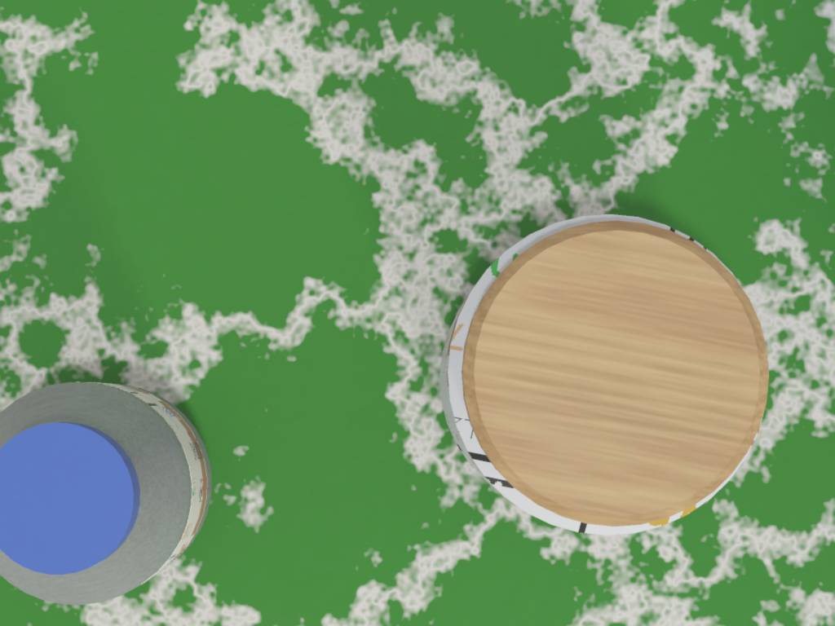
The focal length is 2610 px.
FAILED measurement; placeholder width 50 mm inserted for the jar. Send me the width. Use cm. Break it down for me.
Depth ≈ 49.7 cm
Edge pixels: (478, 281), (738, 467)
Size in the image = sqrt((738 - 478)^2 + (467 - 281)^2) = 320 px
True size = depth * size in the image / focal length = 49.7 * 320 / 2610 = 6.1 cm
